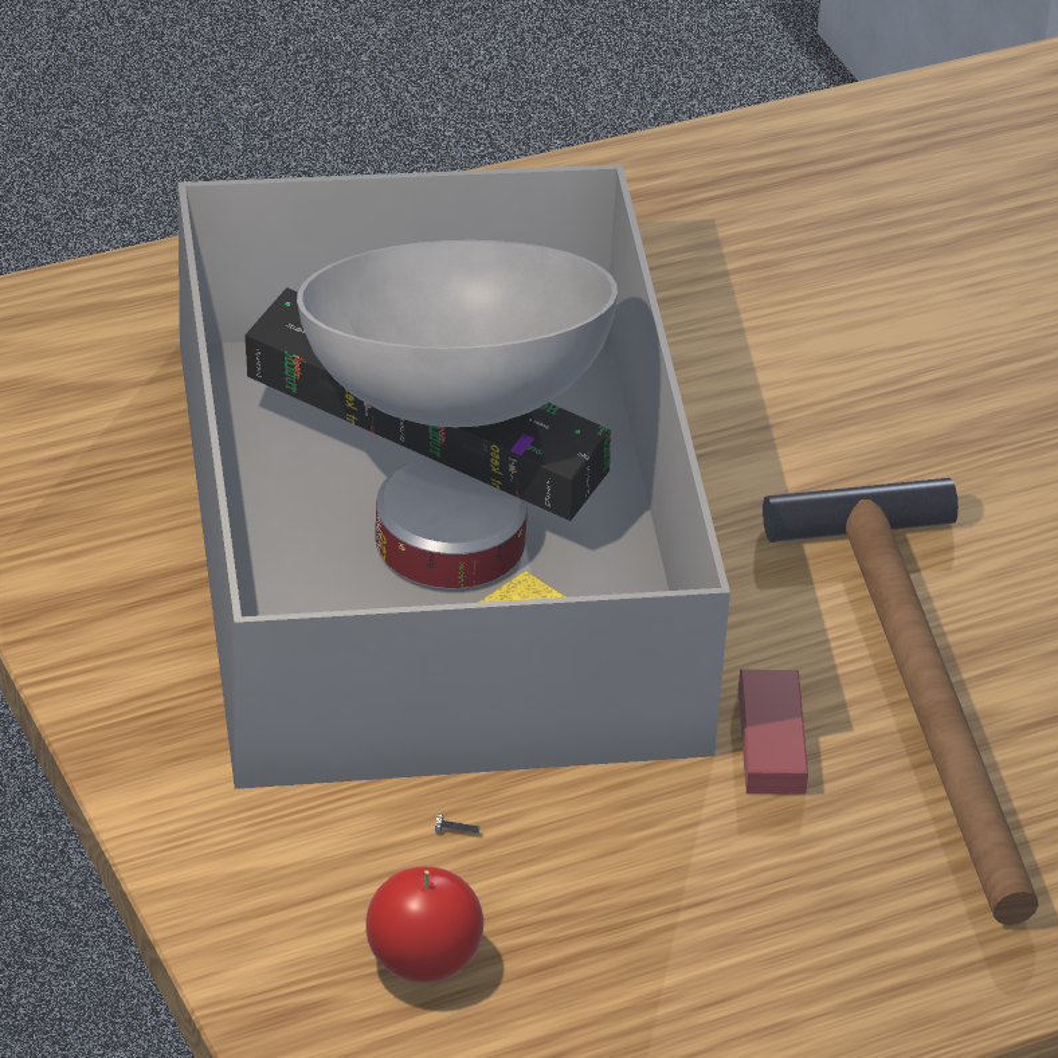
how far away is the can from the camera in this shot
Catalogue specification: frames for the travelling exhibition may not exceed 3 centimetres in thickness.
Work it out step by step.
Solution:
True span ~ 8.6 cm
Edges: (376, 499), (515, 562)
Span in pixels = sqrt((515 - 376)**2 + (562 - 499)**2) = 153 px
Focal length ~ 4460 px
Distance from the camera = focal length * true span / span in pixels = 4460 * 8.6 / 153 = 250.7 cm
